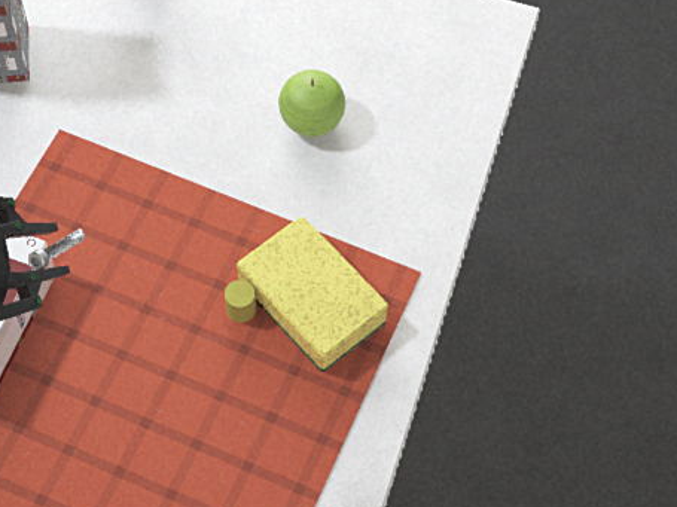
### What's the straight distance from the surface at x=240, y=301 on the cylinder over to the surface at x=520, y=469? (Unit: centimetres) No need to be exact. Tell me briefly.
That's roughly 97 cm.

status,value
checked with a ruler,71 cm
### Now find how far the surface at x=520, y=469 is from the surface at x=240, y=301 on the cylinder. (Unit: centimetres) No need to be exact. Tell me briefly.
71 cm

